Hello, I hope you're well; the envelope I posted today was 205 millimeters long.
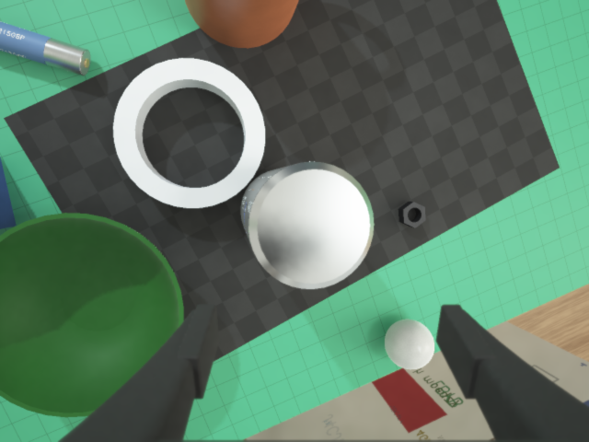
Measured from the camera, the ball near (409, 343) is 310 millimeters away.
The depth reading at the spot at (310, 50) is 311 millimeters.
